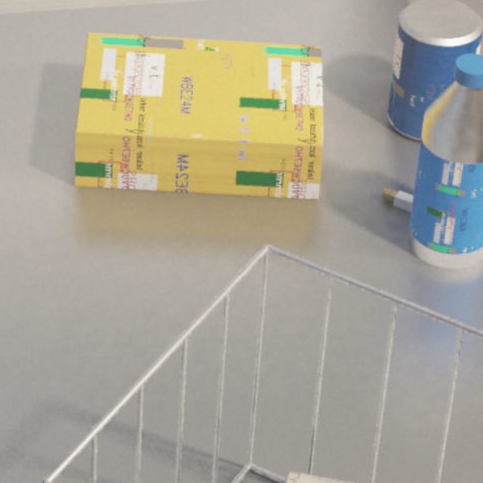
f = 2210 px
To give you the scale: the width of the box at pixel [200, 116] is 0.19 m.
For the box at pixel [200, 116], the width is 0.19 m.
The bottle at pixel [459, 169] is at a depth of 1.63 m.
